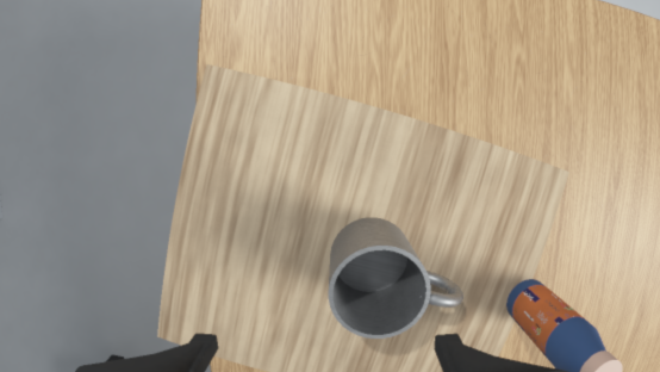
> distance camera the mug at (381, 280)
32.8 cm
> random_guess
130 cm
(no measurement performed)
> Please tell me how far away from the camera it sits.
32.8 cm
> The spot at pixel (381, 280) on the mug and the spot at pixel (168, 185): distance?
111.3 cm
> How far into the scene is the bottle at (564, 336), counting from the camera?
23.6 cm
